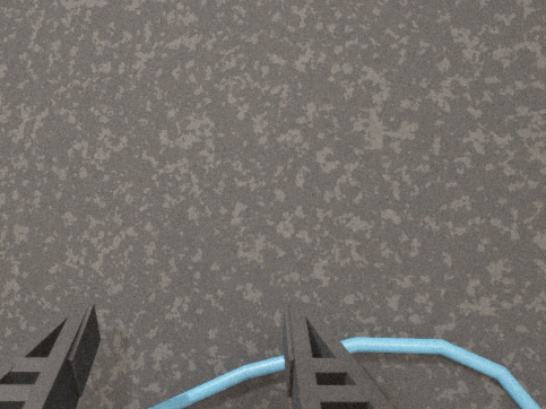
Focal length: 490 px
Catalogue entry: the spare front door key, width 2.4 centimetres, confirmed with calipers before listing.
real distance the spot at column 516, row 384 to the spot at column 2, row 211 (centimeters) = 14.2
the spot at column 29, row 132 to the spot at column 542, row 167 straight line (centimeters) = 14
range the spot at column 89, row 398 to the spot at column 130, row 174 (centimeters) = 6.1
